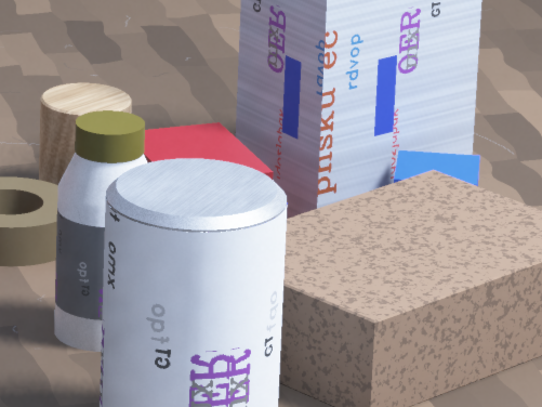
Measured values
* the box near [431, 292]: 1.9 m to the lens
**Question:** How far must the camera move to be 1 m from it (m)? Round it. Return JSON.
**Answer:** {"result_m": 0.9}

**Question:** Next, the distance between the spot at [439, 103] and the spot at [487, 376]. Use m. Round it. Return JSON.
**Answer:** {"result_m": 0.2}

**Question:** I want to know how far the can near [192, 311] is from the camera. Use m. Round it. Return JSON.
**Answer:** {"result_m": 1.8}

